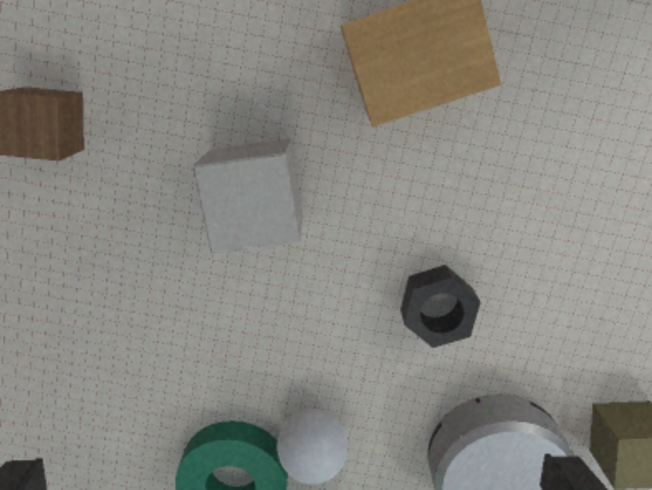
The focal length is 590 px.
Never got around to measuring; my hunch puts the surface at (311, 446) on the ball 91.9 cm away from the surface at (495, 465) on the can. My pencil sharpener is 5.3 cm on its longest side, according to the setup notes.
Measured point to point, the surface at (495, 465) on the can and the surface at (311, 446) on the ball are 10.8 cm apart.
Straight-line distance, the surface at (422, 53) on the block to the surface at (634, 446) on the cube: 25.4 cm.
